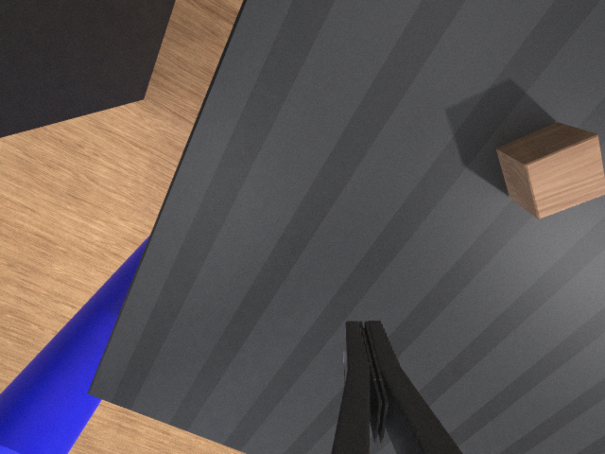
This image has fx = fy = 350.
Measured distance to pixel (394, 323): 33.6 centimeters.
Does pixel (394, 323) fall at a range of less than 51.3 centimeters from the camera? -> yes
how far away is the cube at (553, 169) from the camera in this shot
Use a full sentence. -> The range from the camera to the cube at (553, 169) is 22.1 centimeters.
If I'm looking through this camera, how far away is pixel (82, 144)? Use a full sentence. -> Pixel (82, 144) has a depth from the camera of 137.8 centimeters.
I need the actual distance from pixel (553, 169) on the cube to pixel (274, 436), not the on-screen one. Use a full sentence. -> From pixel (553, 169) on the cube to pixel (274, 436) it is 39.9 centimeters.
